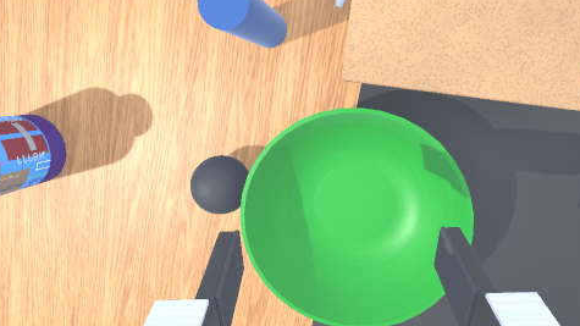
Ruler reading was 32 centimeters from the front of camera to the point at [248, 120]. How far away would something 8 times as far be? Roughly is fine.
256 centimeters
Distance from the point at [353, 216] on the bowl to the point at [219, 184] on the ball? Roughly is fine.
about 12 centimeters
